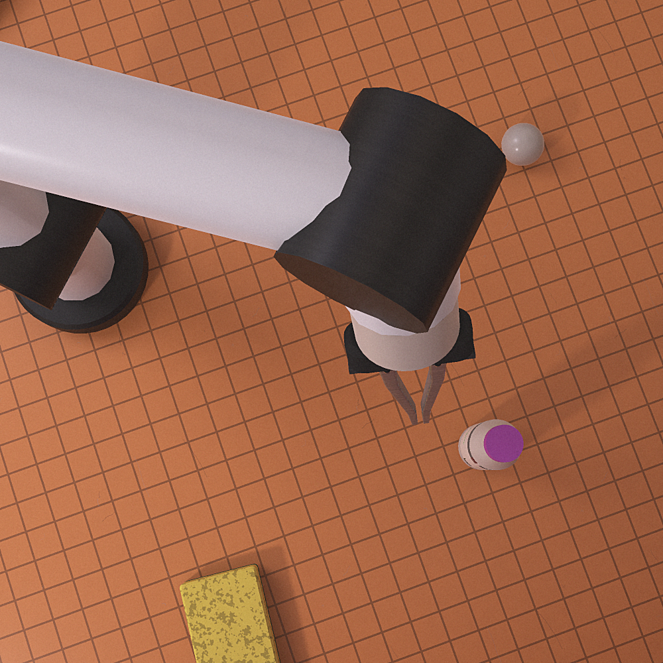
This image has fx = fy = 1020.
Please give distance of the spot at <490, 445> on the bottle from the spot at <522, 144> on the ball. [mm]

295 millimetres.

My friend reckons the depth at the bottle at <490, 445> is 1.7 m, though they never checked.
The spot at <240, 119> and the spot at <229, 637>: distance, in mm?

522 millimetres.

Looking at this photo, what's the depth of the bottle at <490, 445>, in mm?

815 millimetres.

